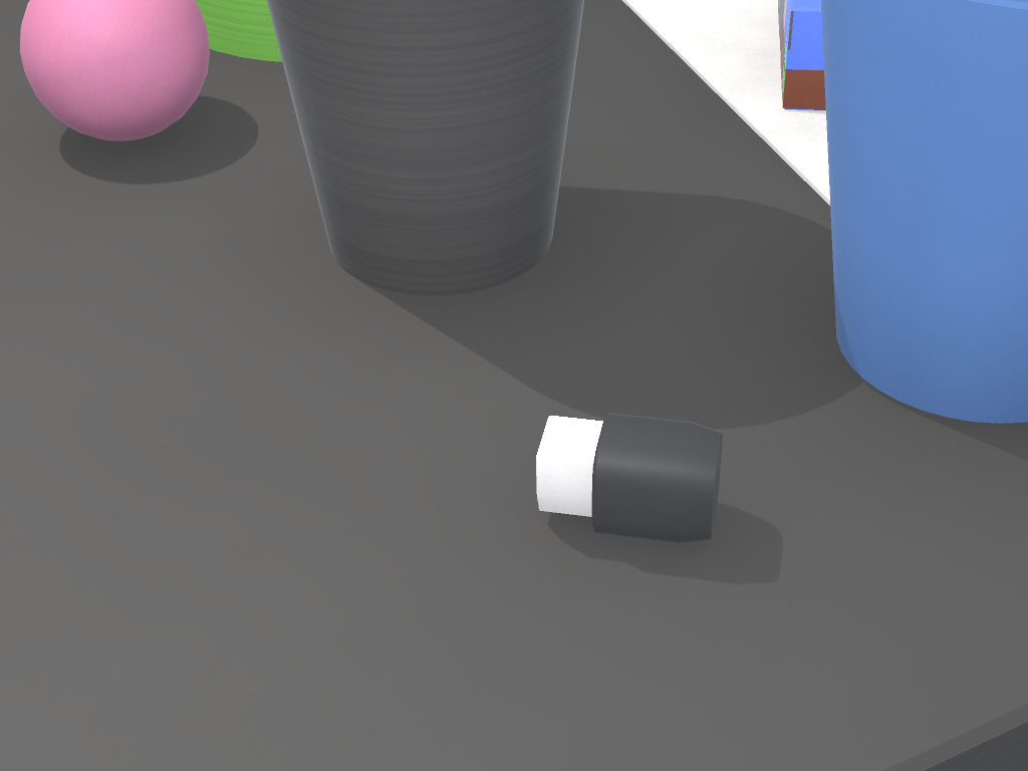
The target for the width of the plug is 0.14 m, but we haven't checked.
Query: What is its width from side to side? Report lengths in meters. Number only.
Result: 0.023
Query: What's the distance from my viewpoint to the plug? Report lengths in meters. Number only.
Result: 0.294
